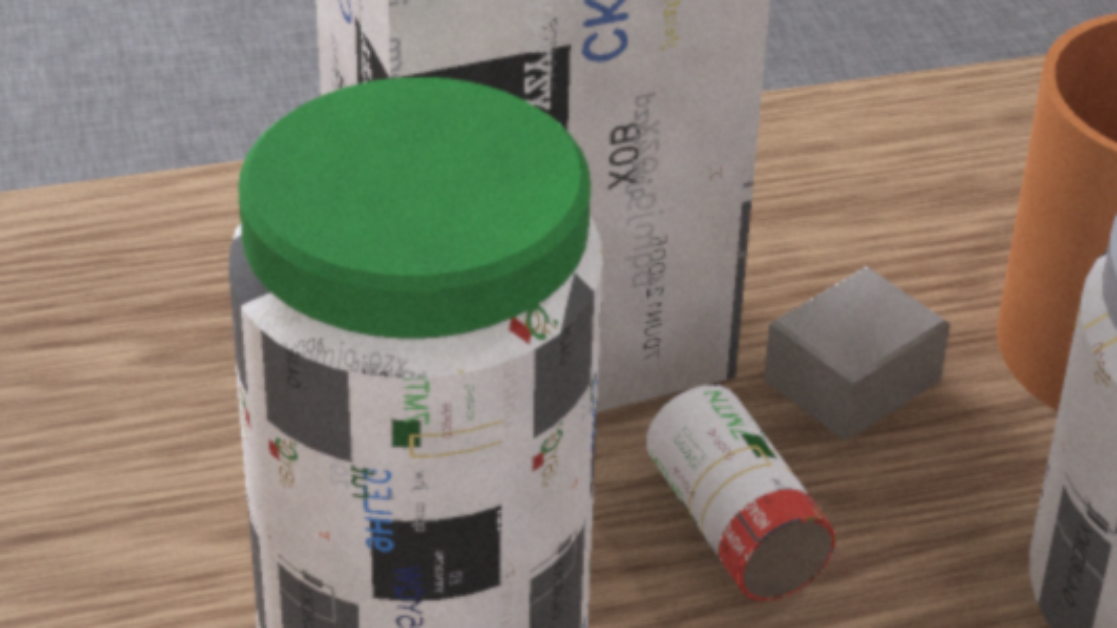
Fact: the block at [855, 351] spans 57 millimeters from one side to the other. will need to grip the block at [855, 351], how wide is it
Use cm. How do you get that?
Physical size = 5.7 cm (given)
So the width is 5.7 cm.
